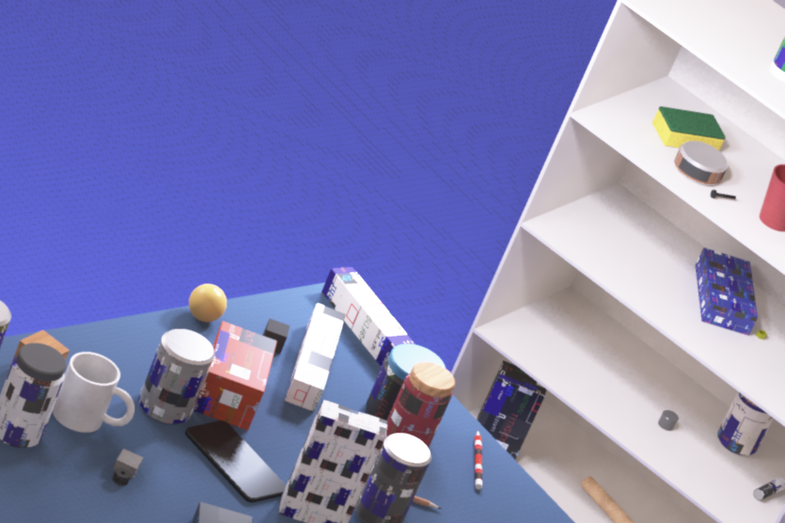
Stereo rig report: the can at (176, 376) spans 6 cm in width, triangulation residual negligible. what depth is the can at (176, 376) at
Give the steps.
True size ≈ 6.0 cm, as given
Edge pixels: (151, 366), (202, 387)
Apparent size = √((202 − 151)² + (387 − 366)²) = 55 px
Focal length ≈ 3770 px
Depth = focal length × true size ÷ apparent size = 3770 × 6.0 ÷ 55 = 411.3 cm
